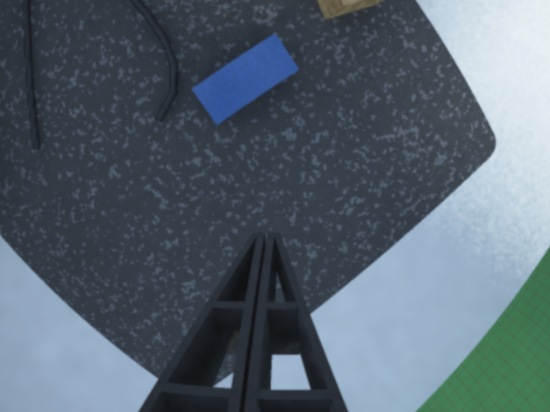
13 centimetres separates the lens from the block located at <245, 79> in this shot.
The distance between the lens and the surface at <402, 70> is 14.9 centimetres.
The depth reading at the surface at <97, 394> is 17.7 centimetres.
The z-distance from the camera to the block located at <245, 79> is 13 centimetres.
